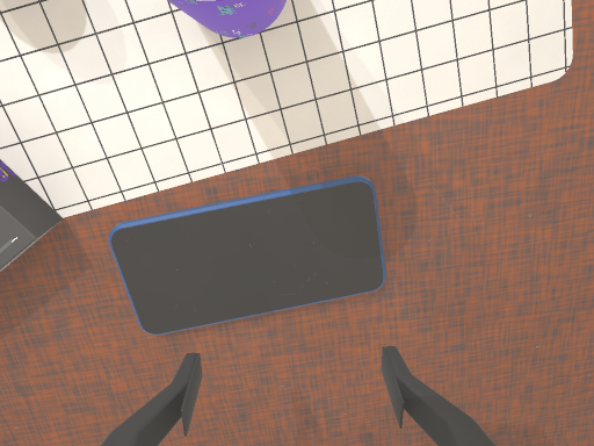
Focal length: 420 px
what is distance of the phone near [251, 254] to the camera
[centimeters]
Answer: Somewhere near 24.8 centimetres.
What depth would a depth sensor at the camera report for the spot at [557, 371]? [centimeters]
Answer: I'd estimate 30.6 centimetres.
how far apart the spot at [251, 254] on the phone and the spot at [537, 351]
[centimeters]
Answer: I'd say 21.5 centimetres.
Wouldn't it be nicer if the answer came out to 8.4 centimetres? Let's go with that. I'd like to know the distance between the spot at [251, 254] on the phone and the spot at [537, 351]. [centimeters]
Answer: About 21.5 centimetres.
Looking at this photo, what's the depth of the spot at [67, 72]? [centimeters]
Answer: Estimated at 21.4 centimetres.
